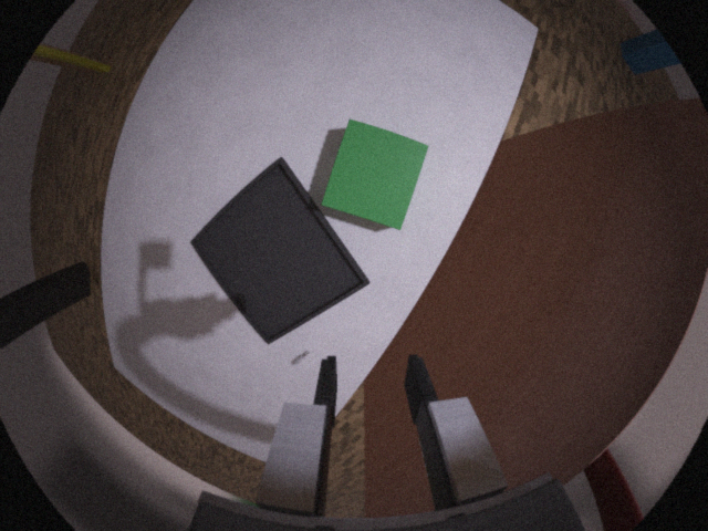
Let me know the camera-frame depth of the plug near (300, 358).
15.5 in

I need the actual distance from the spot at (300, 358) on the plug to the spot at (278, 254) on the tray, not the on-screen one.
7.4 in

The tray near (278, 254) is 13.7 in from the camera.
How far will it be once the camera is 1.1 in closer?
12.6 in

